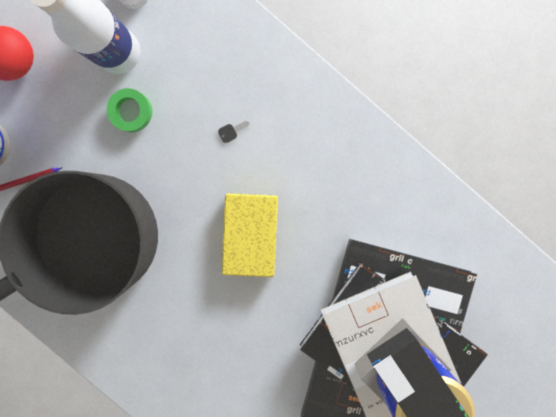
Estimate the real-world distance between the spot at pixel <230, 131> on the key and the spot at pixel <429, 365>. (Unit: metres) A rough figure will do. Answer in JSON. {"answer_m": 0.4}
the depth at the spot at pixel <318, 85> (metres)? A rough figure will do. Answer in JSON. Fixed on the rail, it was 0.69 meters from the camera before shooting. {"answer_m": 0.69}
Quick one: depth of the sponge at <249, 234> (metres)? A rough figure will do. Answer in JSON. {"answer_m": 0.67}
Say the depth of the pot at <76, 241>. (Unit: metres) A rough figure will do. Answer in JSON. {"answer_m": 0.7}
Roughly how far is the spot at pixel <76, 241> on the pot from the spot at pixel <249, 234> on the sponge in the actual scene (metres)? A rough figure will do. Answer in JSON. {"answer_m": 0.22}
